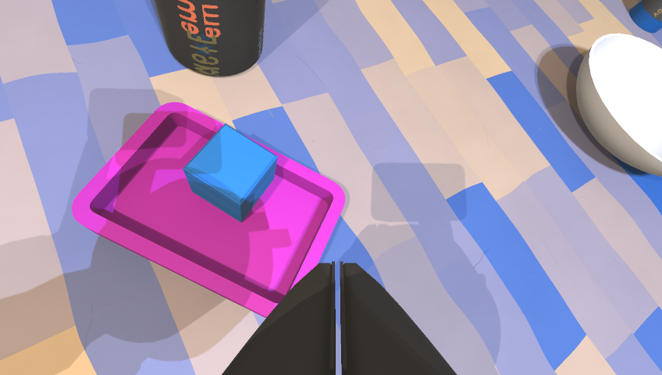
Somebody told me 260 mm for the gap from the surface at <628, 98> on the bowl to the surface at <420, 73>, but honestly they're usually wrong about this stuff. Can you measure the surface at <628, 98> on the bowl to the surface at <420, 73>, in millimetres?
231
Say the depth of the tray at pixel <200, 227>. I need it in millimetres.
180
